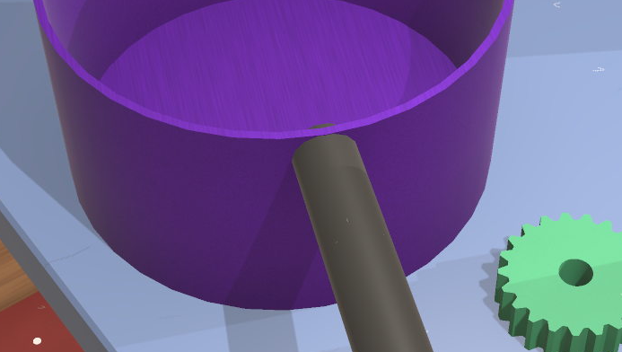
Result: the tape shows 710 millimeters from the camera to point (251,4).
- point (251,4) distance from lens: 710 millimeters.
